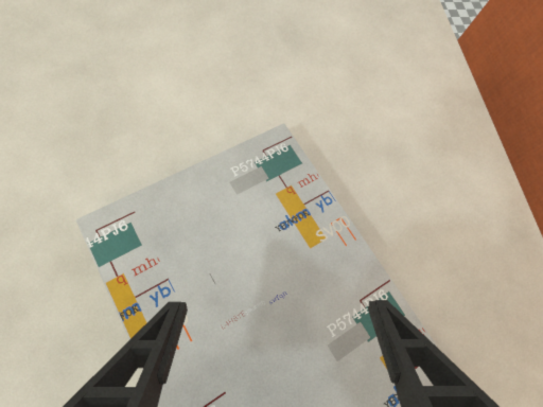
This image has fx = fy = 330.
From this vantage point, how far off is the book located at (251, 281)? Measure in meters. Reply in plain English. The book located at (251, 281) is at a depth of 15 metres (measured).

It looks closer to 0.183 metres, so I'd double-check that 15 metres.

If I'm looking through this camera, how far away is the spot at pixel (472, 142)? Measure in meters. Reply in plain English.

It's 0.266 metres away.

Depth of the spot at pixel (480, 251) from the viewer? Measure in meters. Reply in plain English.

Its depth is about 0.234 metres.

